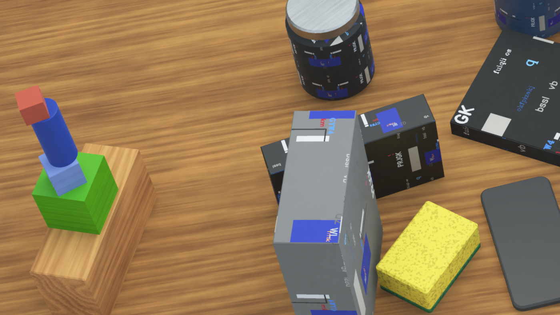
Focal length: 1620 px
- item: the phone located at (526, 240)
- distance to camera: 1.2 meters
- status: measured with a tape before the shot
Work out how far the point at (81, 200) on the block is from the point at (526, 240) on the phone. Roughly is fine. approximately 0.3 meters
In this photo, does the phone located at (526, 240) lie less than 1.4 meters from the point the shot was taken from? yes
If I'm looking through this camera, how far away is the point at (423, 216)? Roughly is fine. approximately 1.2 meters
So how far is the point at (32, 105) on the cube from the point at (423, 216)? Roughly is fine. approximately 0.3 meters
